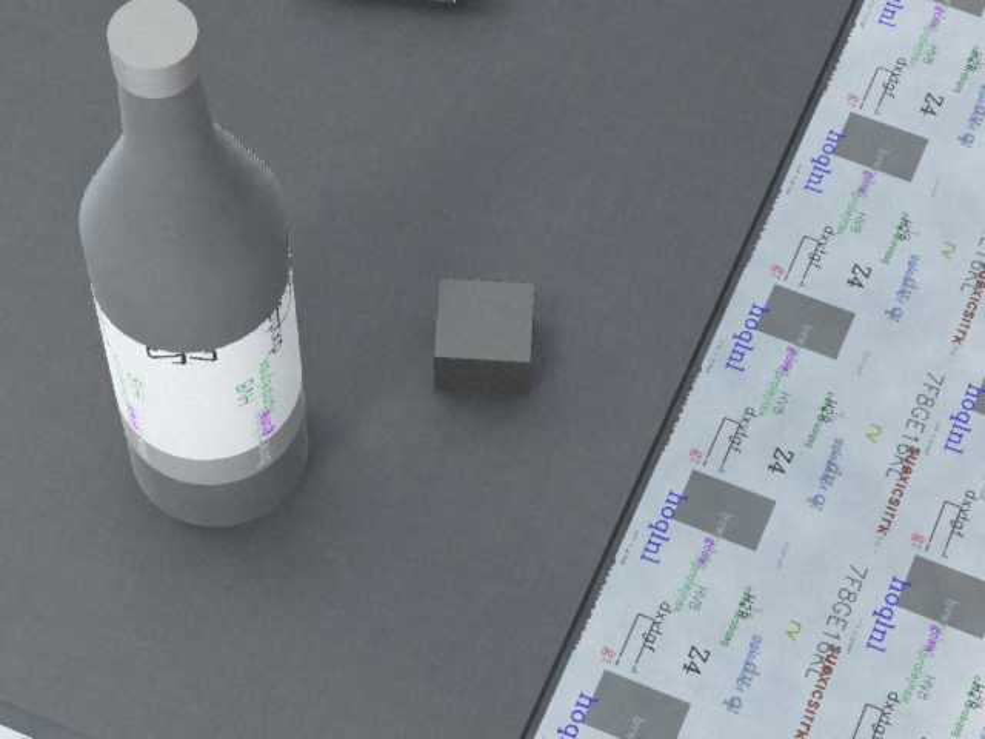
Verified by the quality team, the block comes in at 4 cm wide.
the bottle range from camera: 97 cm
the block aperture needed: 4 cm
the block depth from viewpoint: 115 cm
